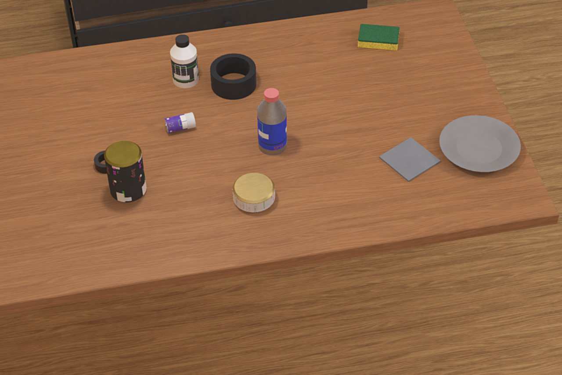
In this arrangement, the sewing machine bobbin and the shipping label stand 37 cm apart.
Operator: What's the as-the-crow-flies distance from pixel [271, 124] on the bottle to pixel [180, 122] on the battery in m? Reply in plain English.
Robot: ~0.22 metres
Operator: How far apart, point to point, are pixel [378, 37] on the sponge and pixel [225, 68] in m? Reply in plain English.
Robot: Around 0.36 metres, point to point.
